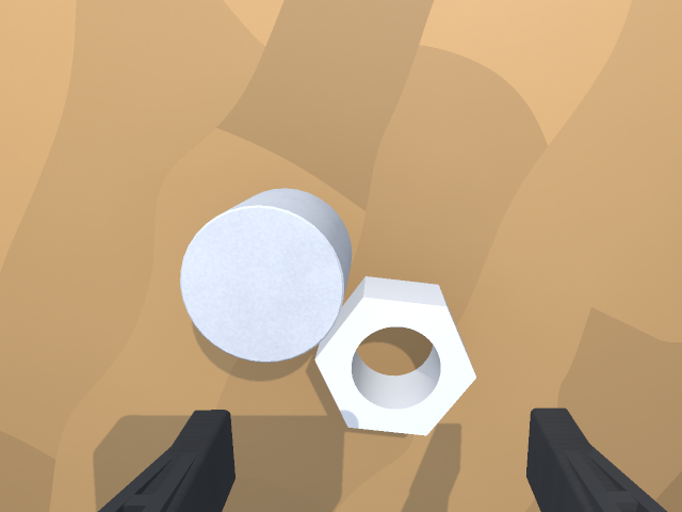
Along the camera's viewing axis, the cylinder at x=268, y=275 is 12.5cm out.
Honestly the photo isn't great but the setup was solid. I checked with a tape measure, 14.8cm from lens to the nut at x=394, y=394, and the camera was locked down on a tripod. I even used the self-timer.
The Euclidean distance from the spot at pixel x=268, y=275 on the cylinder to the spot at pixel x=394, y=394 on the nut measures 5.4cm.
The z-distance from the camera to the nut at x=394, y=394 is 14.8cm.
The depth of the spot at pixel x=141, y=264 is 15.6cm.
